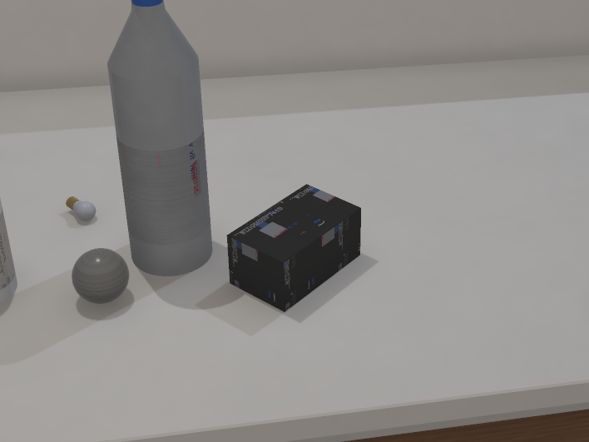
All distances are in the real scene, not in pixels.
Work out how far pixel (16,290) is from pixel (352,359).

around 14.4 in

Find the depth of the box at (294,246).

around 41.4 in

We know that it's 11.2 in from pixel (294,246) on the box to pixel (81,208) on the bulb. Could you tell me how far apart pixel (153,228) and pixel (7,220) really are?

around 8.8 in

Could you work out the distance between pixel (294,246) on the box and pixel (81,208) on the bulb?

11.2 in

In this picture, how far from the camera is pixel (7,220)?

around 48 in

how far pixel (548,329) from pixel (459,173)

around 12.1 in

